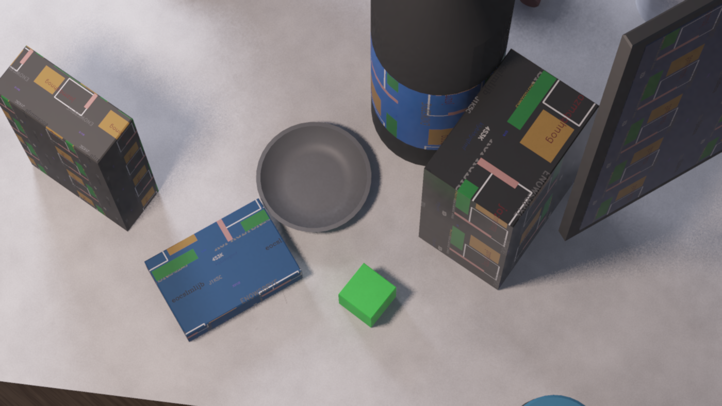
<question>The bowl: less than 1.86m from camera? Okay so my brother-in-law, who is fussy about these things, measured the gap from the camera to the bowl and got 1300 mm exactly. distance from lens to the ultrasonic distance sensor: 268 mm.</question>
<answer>Yes.</answer>
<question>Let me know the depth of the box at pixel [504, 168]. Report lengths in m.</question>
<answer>1.15m.</answer>
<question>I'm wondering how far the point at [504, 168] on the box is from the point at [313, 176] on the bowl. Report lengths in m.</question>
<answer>0.19m.</answer>
